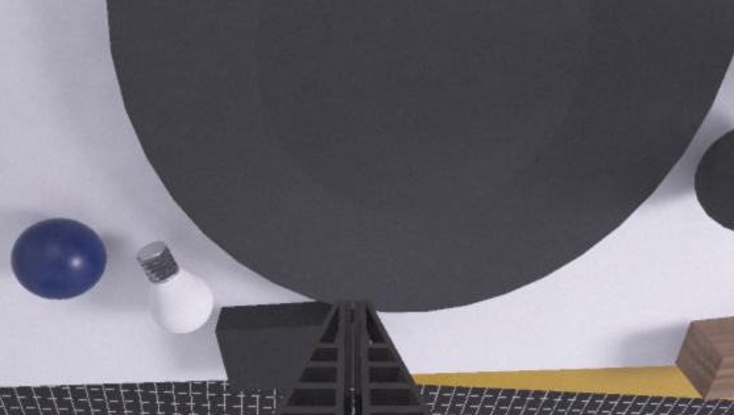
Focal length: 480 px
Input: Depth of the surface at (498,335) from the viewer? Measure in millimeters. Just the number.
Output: 324
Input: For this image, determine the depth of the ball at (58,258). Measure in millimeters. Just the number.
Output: 228
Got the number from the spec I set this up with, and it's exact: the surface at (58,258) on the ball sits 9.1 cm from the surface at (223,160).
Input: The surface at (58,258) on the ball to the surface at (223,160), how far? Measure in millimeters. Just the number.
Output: 91
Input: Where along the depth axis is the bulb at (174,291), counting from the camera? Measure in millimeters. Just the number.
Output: 251
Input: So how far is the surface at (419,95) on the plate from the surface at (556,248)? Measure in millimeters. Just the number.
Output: 112
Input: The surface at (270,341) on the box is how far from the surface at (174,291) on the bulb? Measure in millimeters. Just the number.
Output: 63
